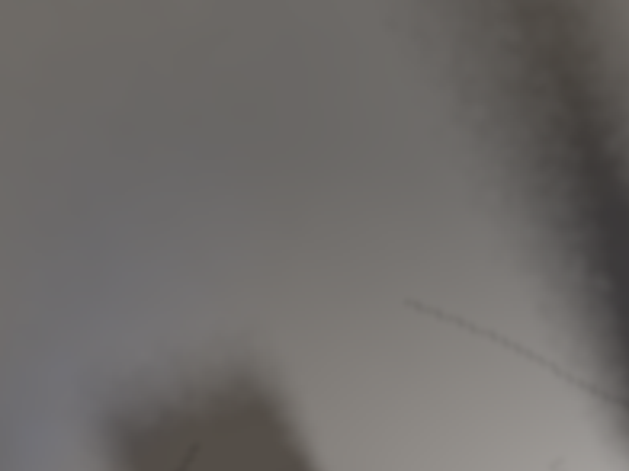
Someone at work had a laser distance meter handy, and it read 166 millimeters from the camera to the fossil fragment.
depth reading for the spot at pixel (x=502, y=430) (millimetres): 147
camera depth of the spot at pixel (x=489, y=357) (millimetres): 145
